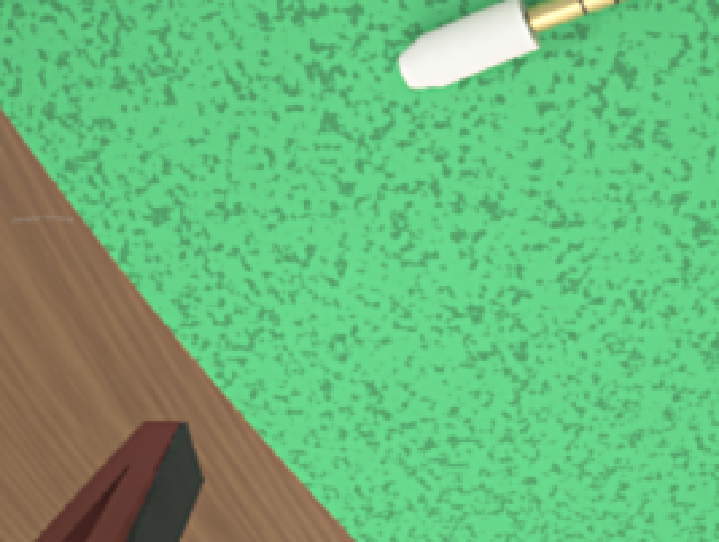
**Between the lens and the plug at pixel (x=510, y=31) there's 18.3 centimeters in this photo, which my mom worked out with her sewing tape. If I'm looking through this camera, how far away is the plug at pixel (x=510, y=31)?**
18.3 centimeters.

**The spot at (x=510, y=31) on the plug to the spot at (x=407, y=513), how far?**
It comes to 18.1 centimeters.

